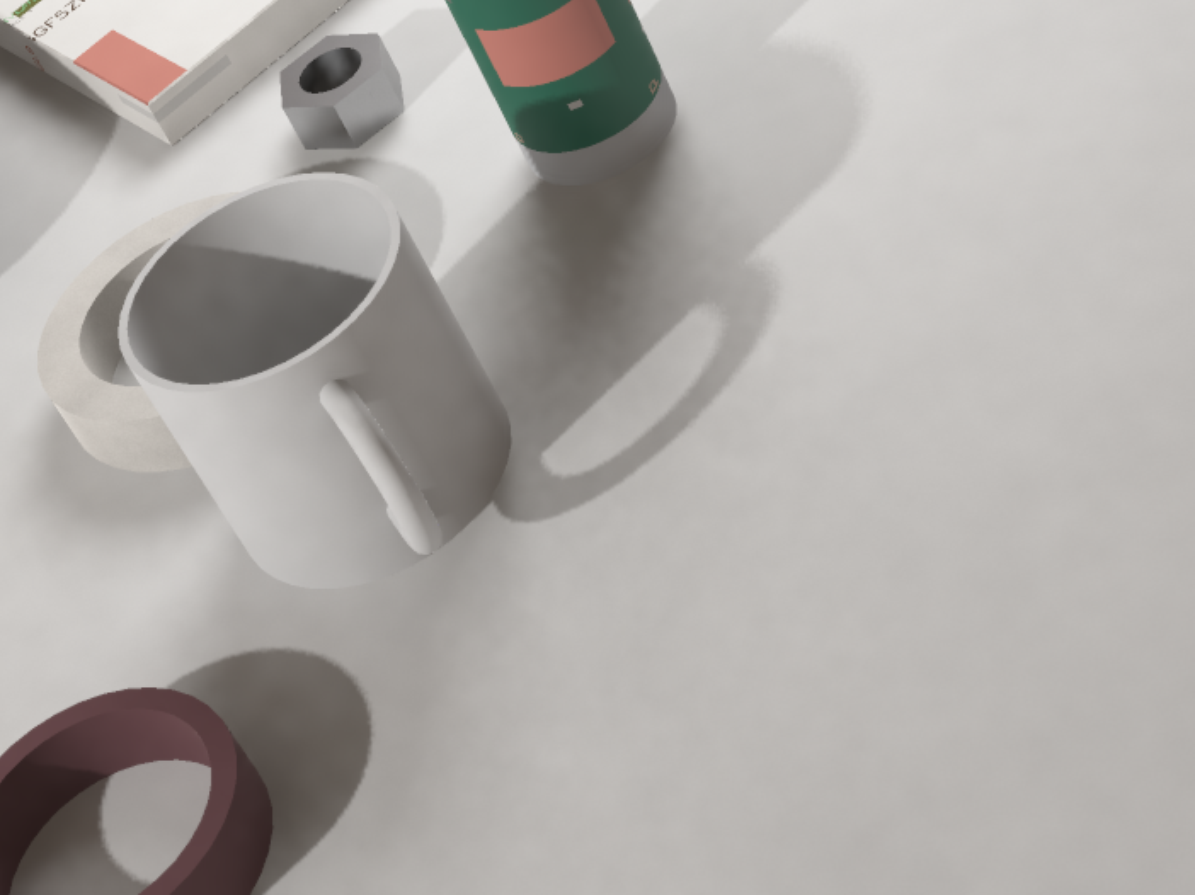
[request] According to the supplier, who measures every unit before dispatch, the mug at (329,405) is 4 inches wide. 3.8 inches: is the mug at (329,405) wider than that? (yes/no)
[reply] yes
